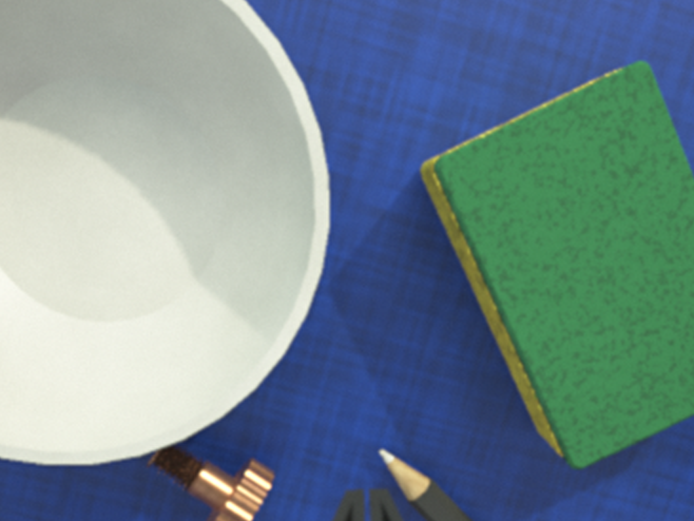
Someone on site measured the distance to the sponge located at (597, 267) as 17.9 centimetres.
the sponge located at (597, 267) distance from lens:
17.9 centimetres
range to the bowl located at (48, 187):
20 centimetres
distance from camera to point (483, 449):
21.2 centimetres
